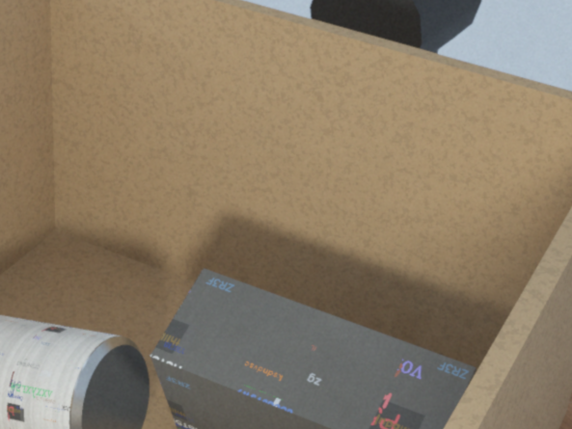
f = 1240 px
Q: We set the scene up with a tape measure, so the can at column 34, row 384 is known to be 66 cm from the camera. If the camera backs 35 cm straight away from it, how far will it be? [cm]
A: 101
